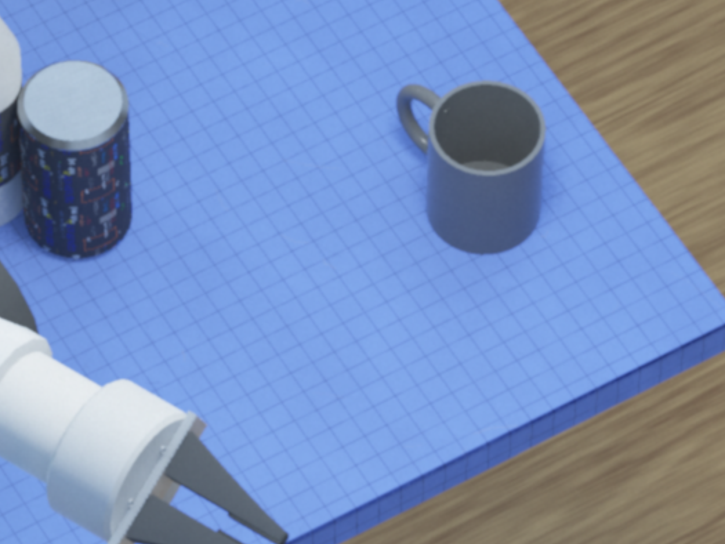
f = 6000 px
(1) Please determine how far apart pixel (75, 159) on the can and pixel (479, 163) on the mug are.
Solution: 0.27 m
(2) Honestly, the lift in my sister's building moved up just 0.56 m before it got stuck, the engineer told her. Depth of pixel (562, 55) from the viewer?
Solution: 4.77 m
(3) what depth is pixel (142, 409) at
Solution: 3.27 m
